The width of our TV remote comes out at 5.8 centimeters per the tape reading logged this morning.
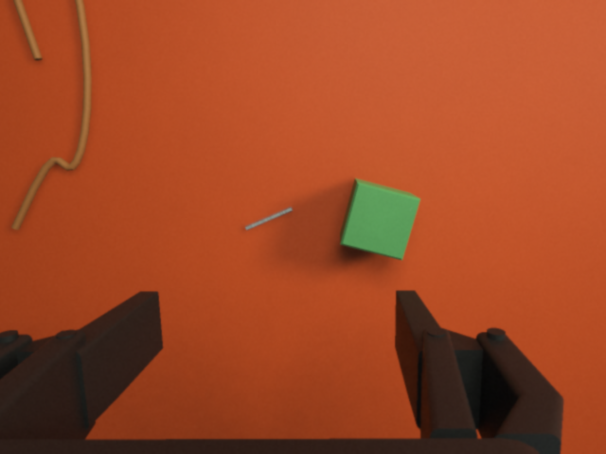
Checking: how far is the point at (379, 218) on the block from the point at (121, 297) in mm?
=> 177 millimetres
